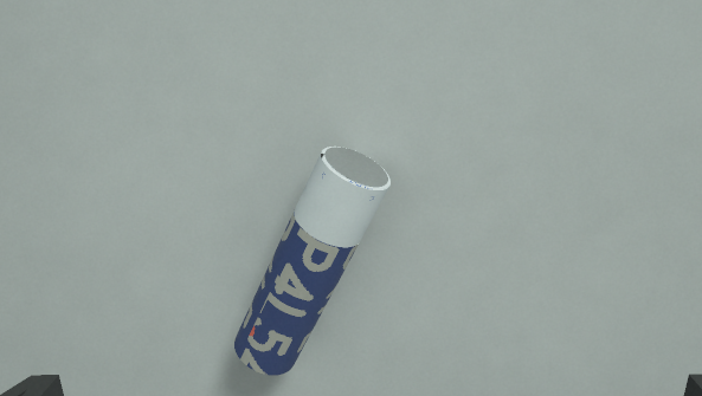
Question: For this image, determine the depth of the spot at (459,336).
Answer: 13.9 centimetres.

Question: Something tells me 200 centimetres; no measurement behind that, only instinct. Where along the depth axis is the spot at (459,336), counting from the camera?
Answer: 13.9 centimetres.

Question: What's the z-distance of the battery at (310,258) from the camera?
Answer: 11.9 centimetres.

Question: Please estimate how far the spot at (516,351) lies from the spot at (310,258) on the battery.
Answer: 5.3 centimetres.

